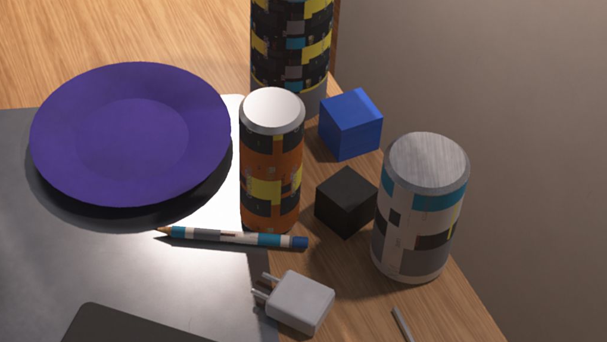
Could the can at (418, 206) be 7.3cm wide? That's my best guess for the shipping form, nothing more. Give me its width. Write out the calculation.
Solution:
Depth ≈ 75.5 cm
Edge pixels: (377, 197), (457, 217)
Size in pixels = √((457 − 377)² + (217 − 197)²) = 82 px
Focal length ≈ 960 px
True size = depth × size in pixels ÷ focal length = 75.5 × 82 ÷ 960 = 6.4 cm
